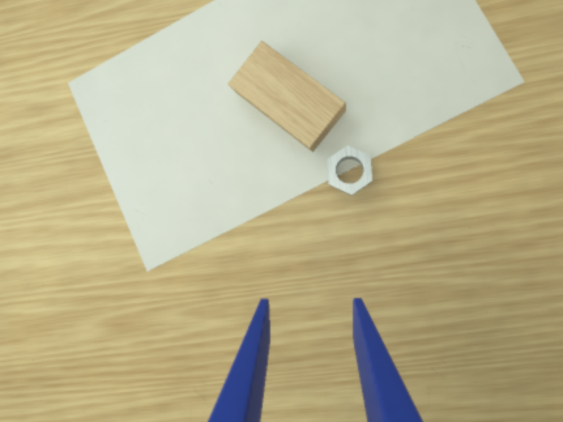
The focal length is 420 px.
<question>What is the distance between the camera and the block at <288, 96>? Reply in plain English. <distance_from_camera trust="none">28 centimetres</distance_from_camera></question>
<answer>It's 37.2 centimetres away.</answer>
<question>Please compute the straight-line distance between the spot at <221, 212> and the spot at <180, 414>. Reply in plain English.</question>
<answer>~19.5 centimetres</answer>
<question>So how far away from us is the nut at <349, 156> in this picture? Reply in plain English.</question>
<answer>I'd estimate 37.2 centimetres.</answer>
